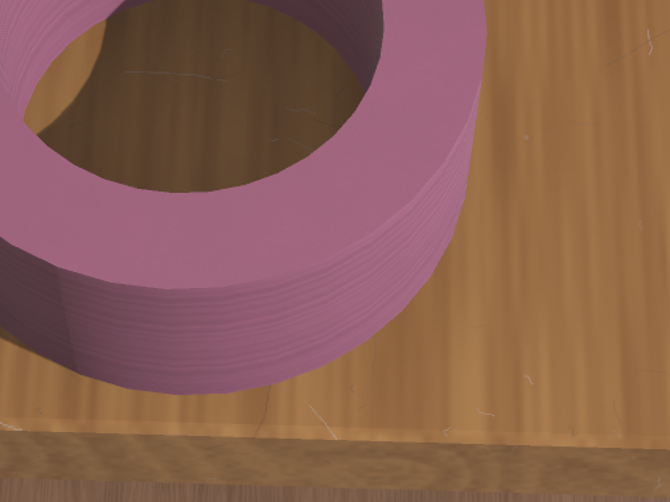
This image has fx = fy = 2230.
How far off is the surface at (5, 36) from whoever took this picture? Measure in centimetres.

about 44.6 centimeters

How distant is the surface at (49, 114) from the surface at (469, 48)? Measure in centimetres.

about 10 centimeters

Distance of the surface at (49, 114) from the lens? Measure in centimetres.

about 47.6 centimeters

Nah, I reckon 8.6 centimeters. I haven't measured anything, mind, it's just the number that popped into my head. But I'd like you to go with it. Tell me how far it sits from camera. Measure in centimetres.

about 47.6 centimeters

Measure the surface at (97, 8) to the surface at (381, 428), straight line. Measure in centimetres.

about 11.3 centimeters

